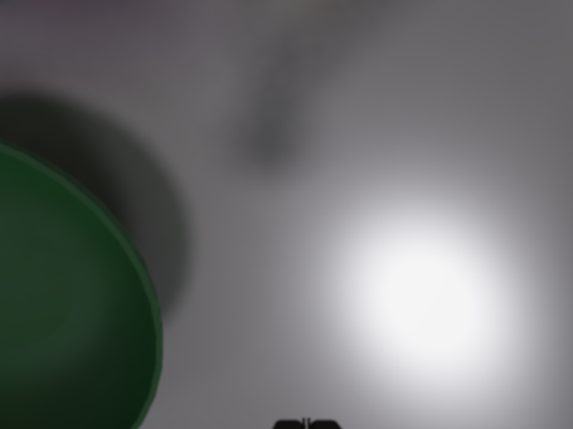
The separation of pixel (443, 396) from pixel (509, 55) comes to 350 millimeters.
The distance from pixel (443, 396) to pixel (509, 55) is 350 millimeters.
